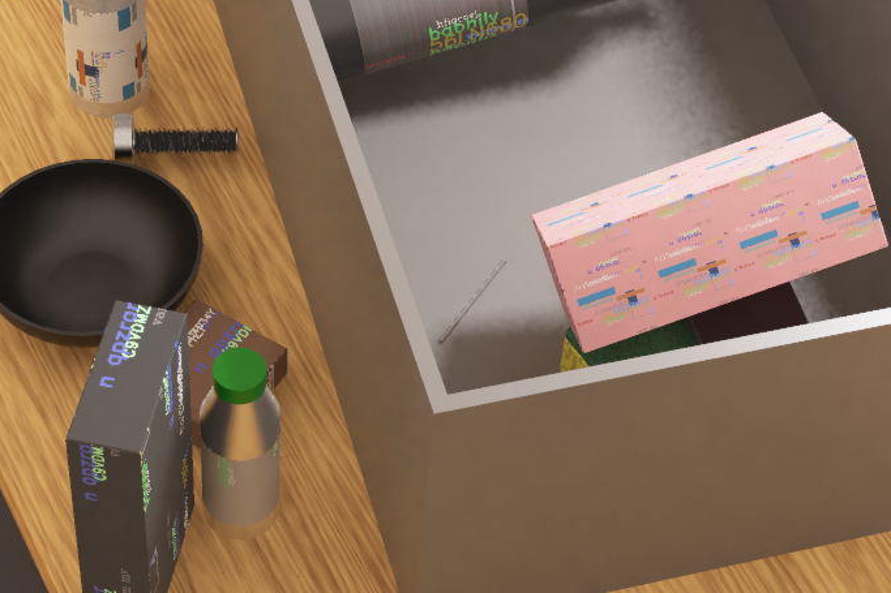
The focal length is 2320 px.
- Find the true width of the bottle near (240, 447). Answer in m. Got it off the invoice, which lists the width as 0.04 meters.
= 0.04
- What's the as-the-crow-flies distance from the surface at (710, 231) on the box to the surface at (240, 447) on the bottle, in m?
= 0.28
